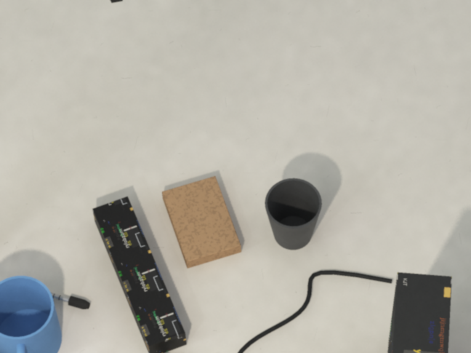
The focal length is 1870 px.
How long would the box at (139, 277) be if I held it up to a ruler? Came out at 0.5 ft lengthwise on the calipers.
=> 0.5 ft
